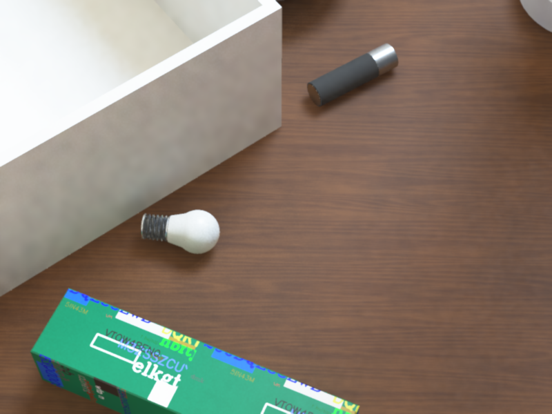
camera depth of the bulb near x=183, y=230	72.2 cm
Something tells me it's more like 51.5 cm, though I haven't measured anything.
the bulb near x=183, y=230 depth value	72.2 cm
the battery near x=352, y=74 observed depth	79.6 cm
